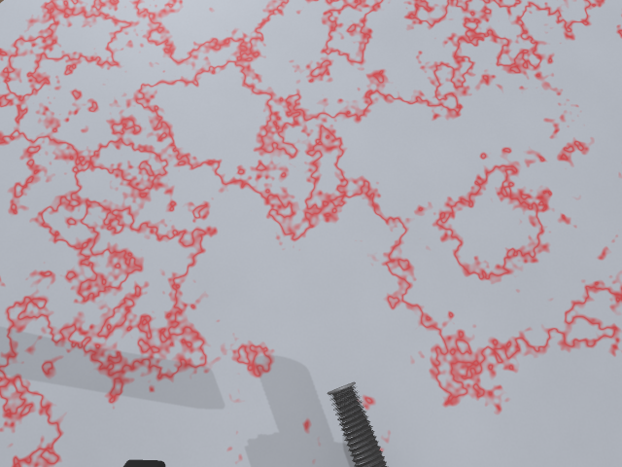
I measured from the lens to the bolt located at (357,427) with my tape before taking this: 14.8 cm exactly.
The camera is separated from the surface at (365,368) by 16.4 cm.
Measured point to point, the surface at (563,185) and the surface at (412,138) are 4.7 cm apart.
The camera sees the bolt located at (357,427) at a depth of 14.8 cm.
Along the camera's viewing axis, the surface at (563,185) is 17.8 cm out.
